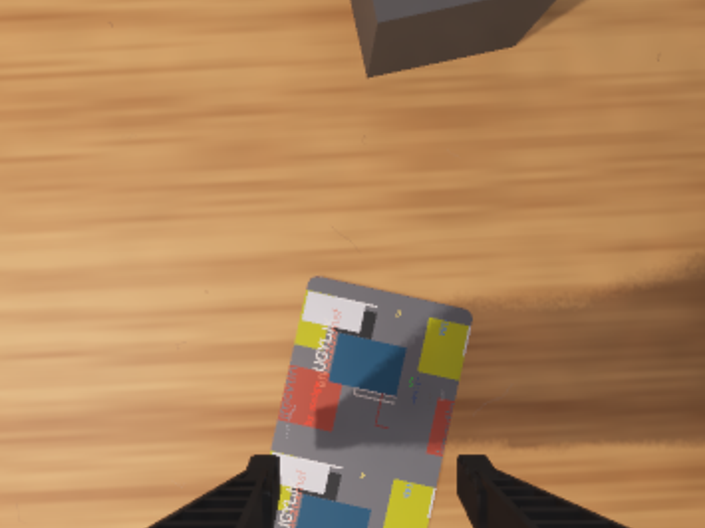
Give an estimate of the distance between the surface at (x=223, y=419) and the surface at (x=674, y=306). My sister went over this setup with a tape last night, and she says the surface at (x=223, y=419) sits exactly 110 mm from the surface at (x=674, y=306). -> 110 mm.
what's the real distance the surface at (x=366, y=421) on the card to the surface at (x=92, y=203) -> 83 mm.
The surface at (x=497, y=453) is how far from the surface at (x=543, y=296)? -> 39 mm.
